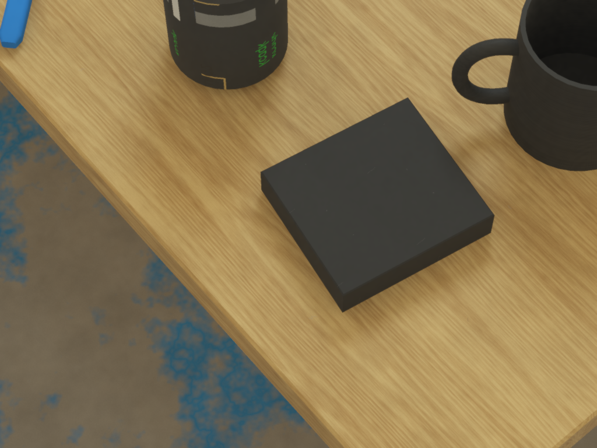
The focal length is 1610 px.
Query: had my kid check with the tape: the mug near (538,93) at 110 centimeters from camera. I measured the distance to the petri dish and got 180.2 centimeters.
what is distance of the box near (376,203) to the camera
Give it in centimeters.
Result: That's 111.7 centimeters.
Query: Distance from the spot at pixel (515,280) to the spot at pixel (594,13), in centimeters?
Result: 20.4 centimeters
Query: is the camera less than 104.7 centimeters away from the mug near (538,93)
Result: no
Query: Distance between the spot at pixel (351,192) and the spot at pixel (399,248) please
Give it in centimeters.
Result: 5.4 centimeters
